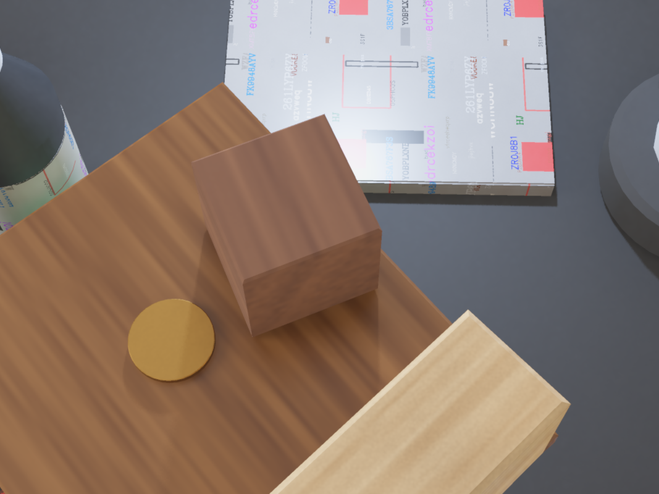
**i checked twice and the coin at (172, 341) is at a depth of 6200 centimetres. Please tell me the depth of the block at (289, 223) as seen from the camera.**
Around 25.1 centimetres.

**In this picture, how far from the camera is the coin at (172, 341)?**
I think there's been a mix-up: it looks like 27.1 centimetres, not 6200 centimetres.

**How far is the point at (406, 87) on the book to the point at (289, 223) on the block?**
Around 40.4 centimetres.

